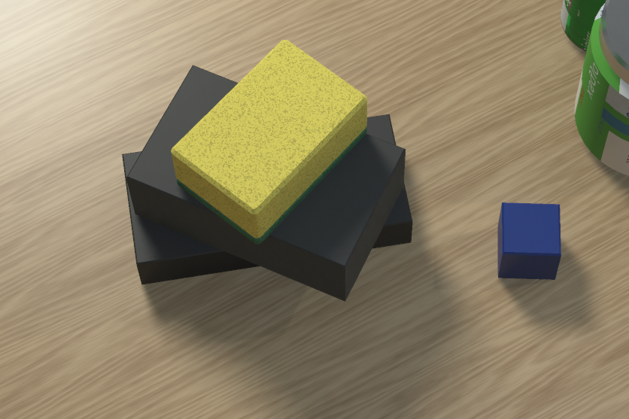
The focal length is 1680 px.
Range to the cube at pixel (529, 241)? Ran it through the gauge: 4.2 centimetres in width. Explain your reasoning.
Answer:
Real size = 4.2 cm (given)
Edge pixels: (497, 241), (560, 241)
Size in pixels = 560 - 497 = 63 px
Distance from the camera = focal length * real size / size in pixels = 1680 * 4.2 / 63 = 112.0 cm
